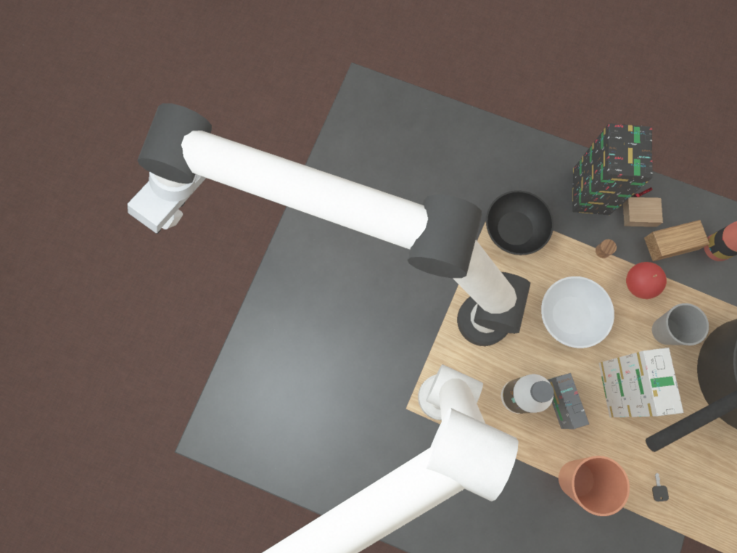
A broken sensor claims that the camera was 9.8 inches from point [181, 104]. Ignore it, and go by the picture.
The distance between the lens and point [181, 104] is 79.8 inches.
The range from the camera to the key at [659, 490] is 40.1 inches.
